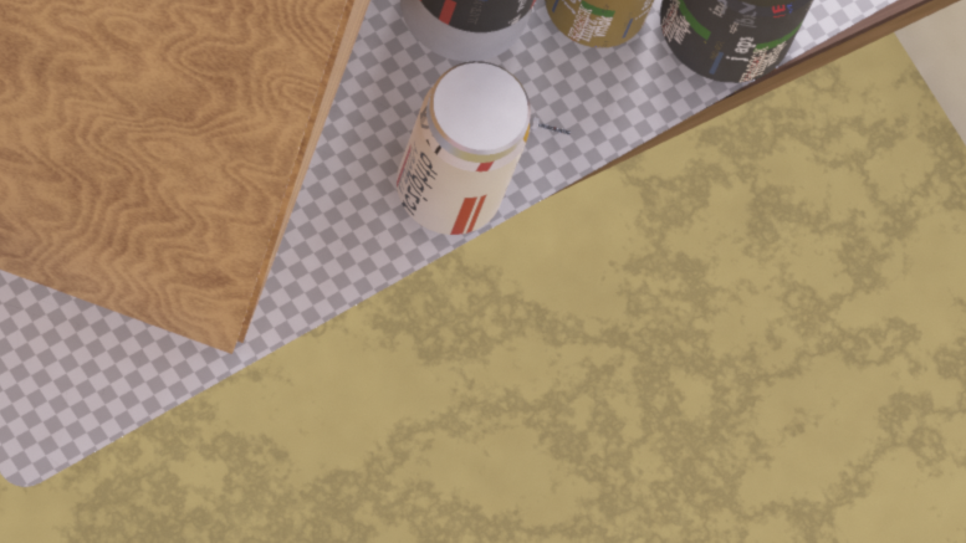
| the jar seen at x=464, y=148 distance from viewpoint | 2.98 m |
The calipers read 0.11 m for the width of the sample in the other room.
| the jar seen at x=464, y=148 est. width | 0.06 m |
